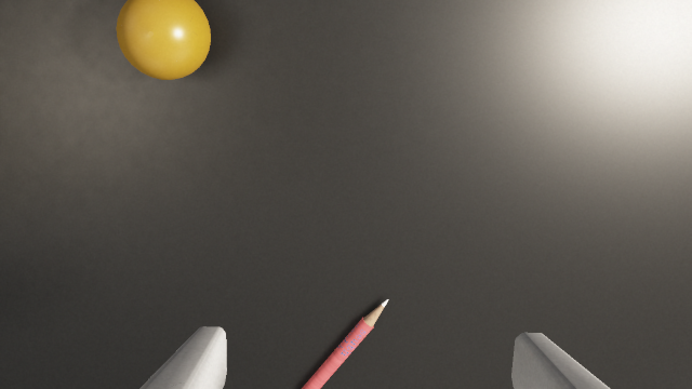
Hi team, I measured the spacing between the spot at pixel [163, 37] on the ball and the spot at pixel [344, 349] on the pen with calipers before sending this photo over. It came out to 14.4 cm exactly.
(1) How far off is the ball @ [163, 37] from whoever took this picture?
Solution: 17.7 cm
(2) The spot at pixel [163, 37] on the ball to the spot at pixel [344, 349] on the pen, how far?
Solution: 14.4 cm
